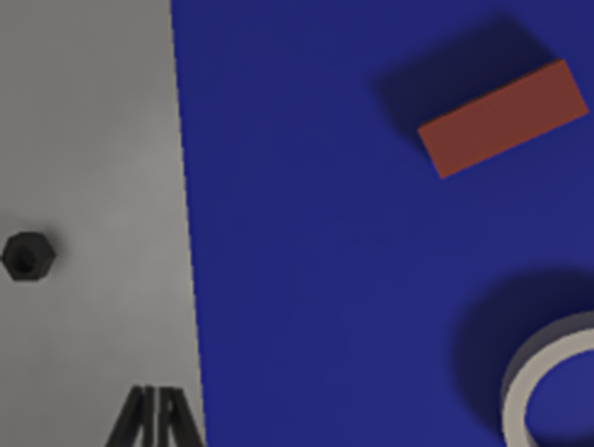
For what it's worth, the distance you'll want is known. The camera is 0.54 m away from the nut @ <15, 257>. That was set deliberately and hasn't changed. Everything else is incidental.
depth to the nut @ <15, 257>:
0.54 m
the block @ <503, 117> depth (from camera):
0.447 m
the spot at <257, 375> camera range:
0.532 m
